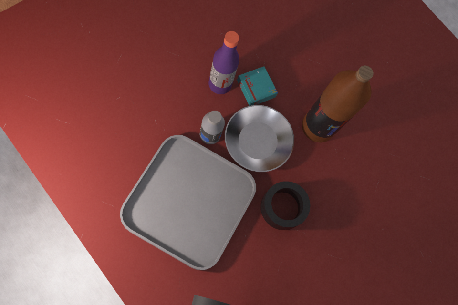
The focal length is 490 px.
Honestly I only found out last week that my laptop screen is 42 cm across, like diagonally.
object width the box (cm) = 8
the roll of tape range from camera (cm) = 115
